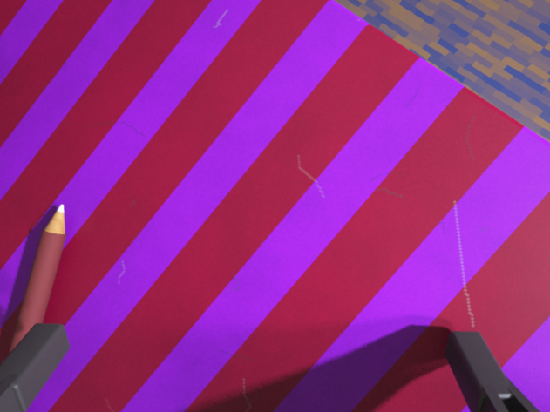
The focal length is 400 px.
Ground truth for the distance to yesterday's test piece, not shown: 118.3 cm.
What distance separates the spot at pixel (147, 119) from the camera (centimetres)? 15.5
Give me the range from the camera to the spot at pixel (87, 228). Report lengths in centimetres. 15.8
